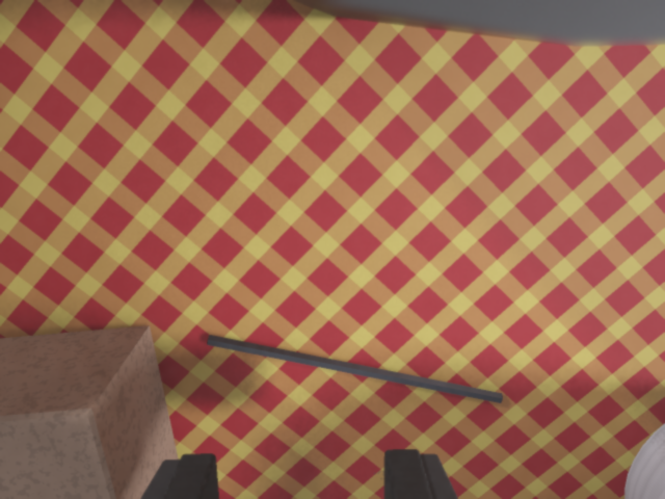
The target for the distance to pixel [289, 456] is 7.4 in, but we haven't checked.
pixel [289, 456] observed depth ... 6.1 in.
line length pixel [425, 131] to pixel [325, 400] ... 3.1 in.
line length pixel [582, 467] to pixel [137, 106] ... 6.4 in.
